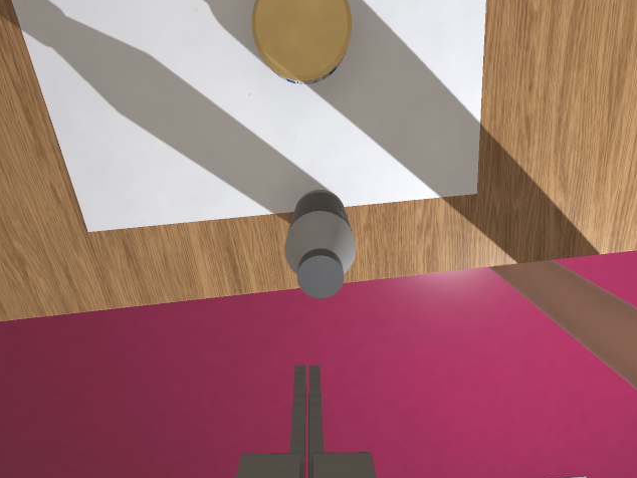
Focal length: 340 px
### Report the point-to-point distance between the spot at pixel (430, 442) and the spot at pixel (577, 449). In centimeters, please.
68.4 centimetres

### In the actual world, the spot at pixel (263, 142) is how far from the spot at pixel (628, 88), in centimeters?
36.3 centimetres

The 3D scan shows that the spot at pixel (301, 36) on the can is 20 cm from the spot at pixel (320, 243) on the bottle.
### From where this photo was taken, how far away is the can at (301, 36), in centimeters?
31.2 centimetres

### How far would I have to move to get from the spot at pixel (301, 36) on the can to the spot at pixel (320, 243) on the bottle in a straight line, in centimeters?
20 centimetres

